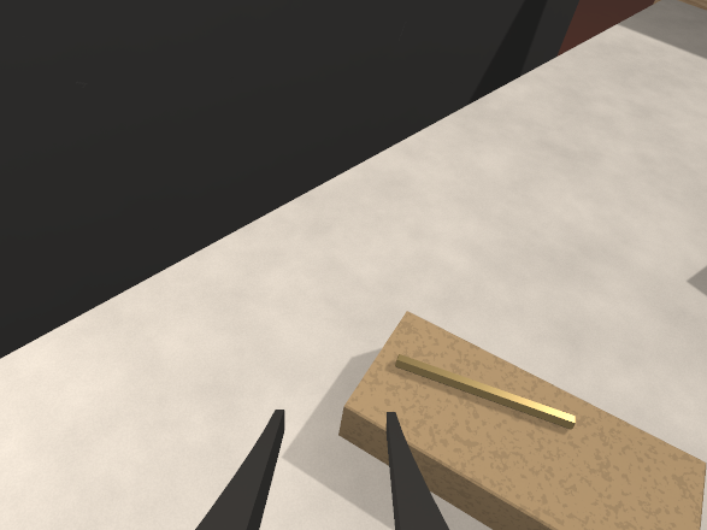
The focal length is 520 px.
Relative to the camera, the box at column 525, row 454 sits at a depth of 202 mm.
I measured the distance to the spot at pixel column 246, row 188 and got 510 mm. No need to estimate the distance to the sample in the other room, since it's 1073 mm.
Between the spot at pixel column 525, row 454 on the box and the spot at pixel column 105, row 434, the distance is 188 mm.
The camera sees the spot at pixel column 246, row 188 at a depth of 510 mm.
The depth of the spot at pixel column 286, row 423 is 251 mm.
